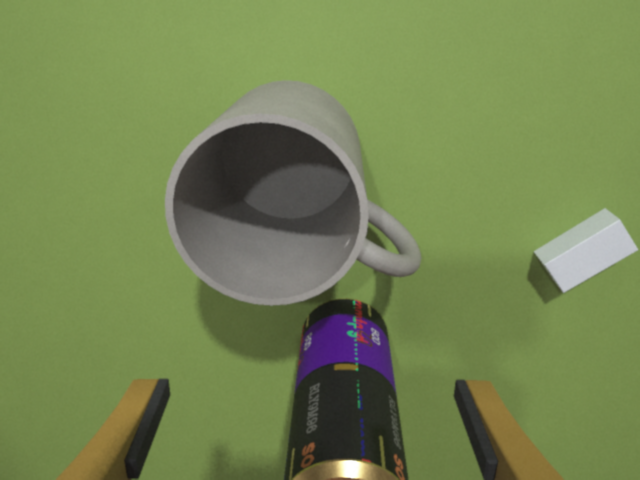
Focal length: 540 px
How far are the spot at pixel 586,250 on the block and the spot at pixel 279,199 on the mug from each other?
6.6 inches.
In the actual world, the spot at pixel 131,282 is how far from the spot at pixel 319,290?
6.3 inches.
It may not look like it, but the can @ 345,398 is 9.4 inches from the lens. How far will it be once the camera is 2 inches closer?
7.4 inches.
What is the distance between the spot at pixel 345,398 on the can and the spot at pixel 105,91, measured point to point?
7.8 inches.
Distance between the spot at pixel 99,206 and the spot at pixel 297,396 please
6.2 inches.
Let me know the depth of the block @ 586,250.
11.3 inches.
